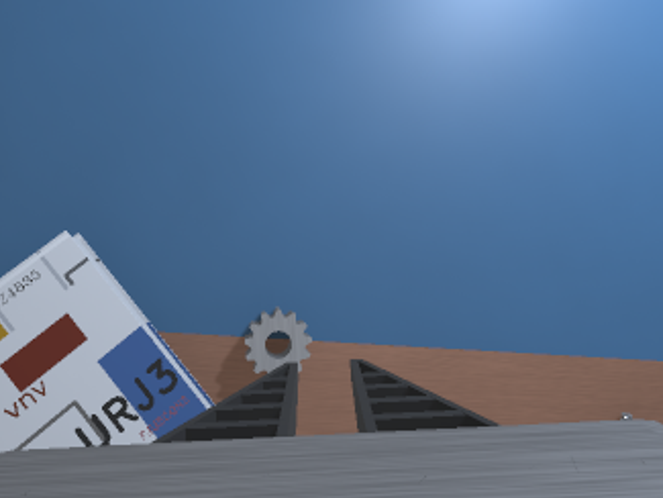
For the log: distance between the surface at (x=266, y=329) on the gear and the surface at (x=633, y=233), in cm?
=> 20.6
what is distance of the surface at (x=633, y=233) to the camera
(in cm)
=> 28.1
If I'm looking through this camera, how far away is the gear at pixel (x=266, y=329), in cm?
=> 23.4
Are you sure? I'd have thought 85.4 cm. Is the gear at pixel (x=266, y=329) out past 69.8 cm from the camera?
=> no
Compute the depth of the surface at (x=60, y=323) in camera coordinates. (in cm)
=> 21.7
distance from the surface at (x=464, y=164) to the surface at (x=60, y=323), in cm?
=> 20.6
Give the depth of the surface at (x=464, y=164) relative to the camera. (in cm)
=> 26.7
